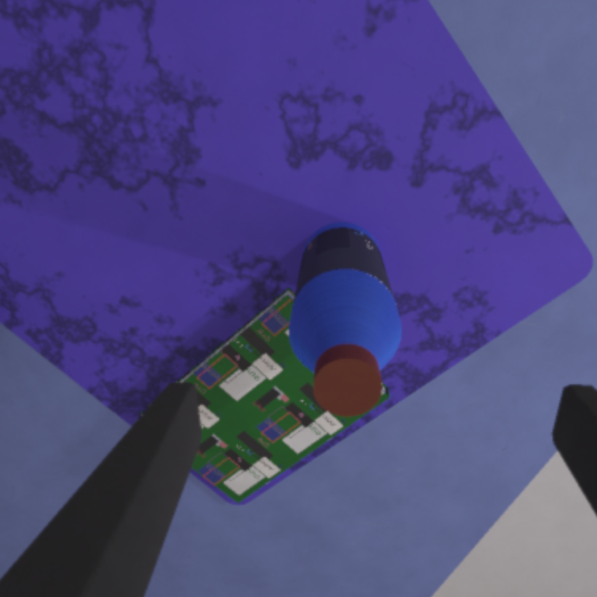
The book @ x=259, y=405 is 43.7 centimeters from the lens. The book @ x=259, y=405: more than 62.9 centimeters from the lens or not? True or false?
false

